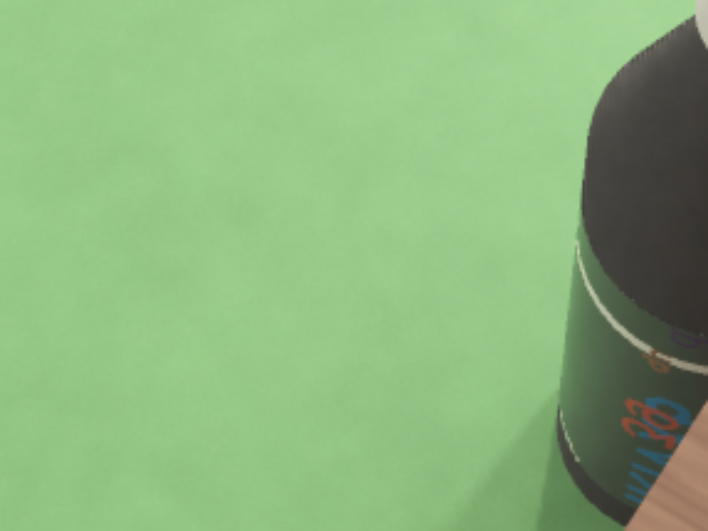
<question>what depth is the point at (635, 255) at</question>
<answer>13.7 inches</answer>
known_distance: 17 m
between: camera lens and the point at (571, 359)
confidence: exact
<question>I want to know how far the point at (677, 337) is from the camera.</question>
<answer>14.3 inches</answer>
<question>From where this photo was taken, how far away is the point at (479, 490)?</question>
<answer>18.4 inches</answer>
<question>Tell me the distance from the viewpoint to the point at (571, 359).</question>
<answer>That 17 m doesn't fit this picture. I'd estimate 16.6 inches.</answer>
